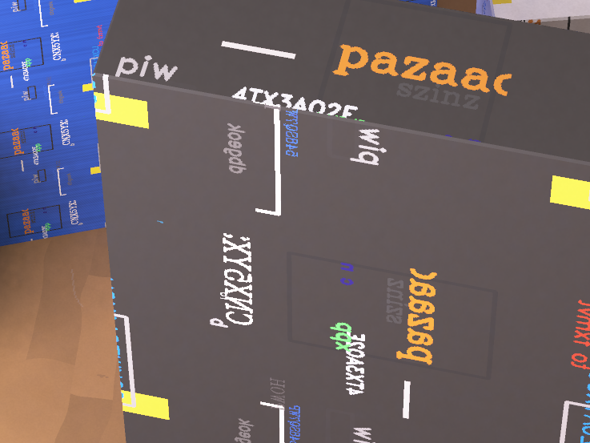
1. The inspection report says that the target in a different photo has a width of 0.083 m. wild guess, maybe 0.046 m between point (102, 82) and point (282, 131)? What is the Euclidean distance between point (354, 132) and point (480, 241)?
0.062 m
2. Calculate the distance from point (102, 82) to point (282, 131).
0.059 m
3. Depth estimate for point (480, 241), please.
1.001 m
